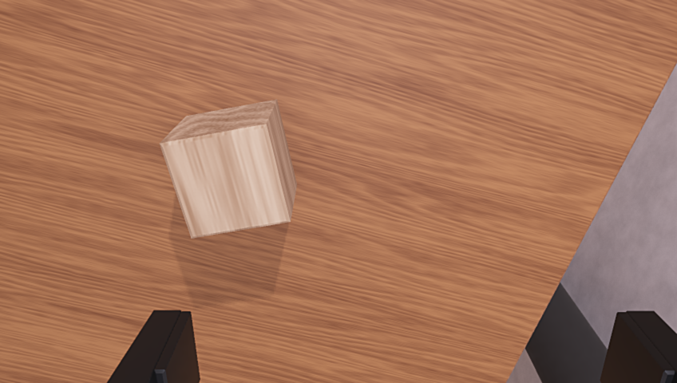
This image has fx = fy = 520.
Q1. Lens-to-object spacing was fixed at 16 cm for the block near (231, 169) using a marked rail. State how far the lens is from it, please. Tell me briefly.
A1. 16 cm from the camera.

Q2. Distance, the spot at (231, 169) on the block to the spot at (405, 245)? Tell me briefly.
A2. 8.2 cm

